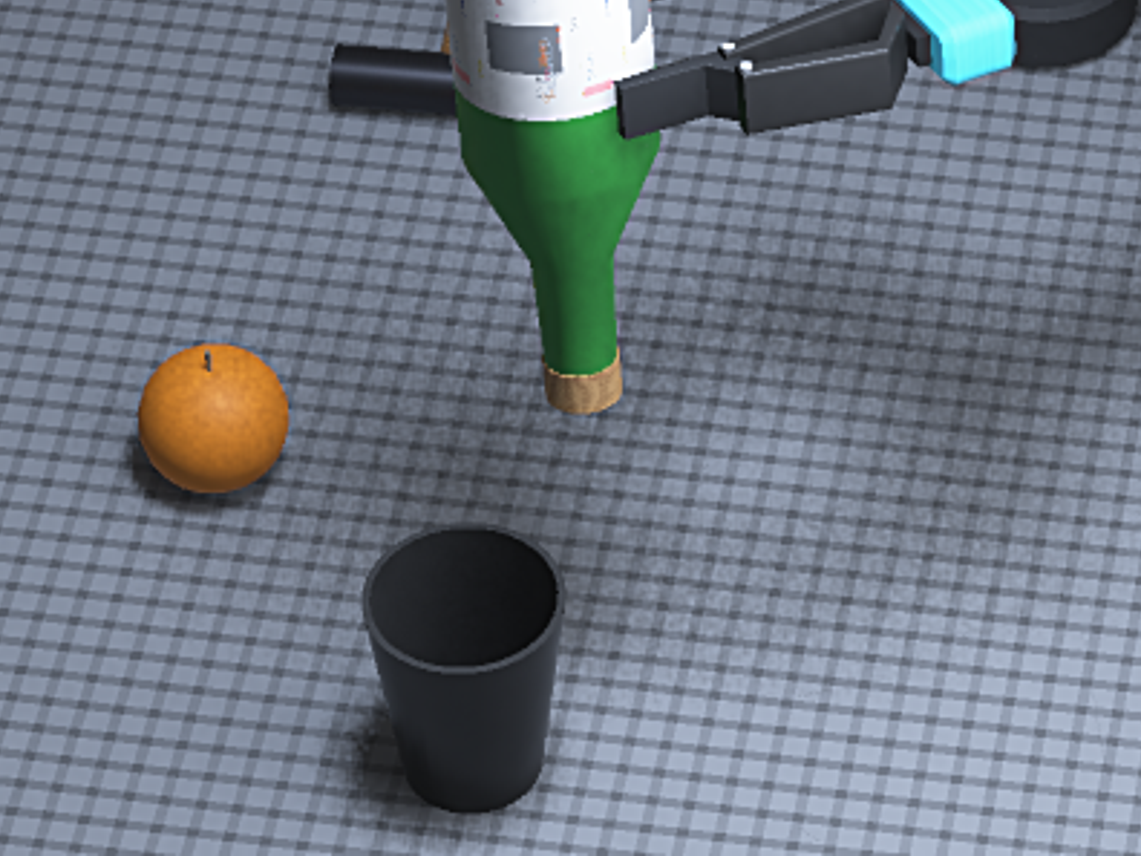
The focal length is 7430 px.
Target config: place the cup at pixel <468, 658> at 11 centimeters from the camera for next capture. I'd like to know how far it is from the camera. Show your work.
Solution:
True size ≈ 11.2 cm
Endpoints: (462, 523), (462, 811)
Size in the image = 811 - 523 = 288 px
Depth = focal length × true size / size in the image = 7430 × 11.2 / 288 = 288.9 cm
